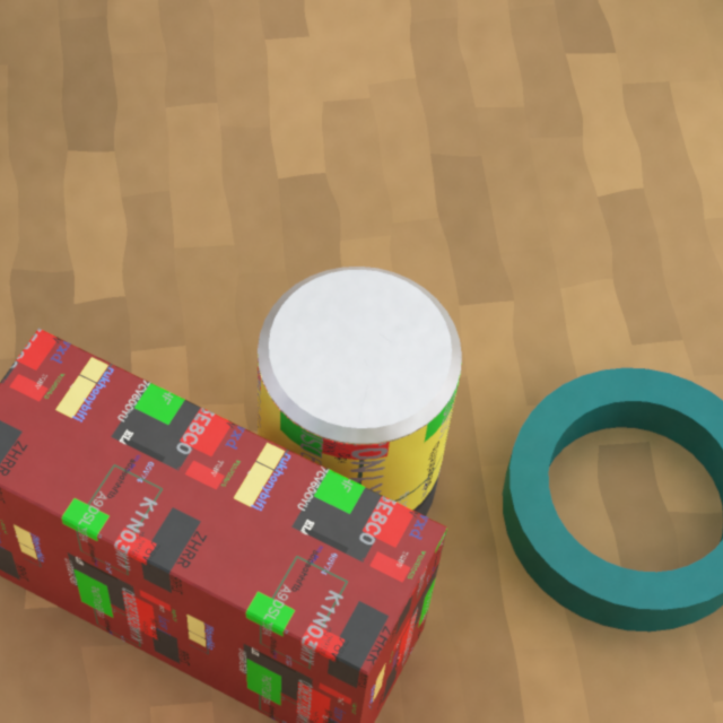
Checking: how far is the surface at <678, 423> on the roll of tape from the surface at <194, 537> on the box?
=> 231 mm
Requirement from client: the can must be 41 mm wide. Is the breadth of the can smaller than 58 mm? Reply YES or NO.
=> NO
